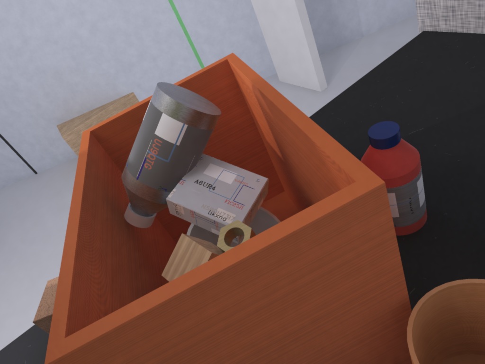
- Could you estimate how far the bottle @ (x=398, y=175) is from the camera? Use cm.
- 36.9 centimeters, roughly.
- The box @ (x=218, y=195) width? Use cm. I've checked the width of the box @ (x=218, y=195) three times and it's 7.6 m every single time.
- That 7.6 m doesn't fit this picture. I'd estimate 7.6 centimeters.
